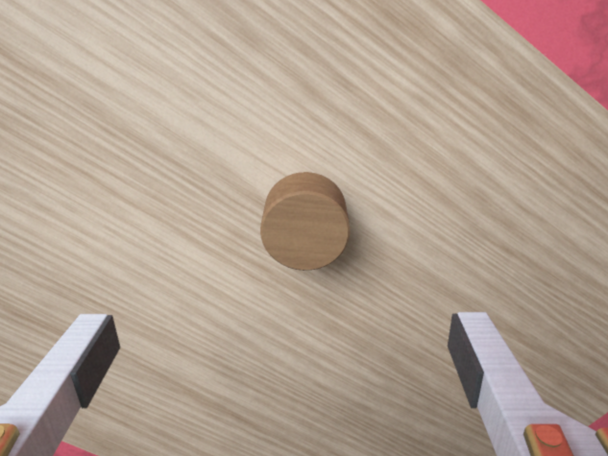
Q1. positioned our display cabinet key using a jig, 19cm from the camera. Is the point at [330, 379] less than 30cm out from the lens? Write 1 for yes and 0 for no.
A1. 1

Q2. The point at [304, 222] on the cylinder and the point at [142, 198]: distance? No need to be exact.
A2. approximately 8cm

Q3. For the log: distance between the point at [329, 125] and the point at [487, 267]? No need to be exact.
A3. approximately 10cm

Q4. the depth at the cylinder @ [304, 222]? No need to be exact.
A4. approximately 19cm

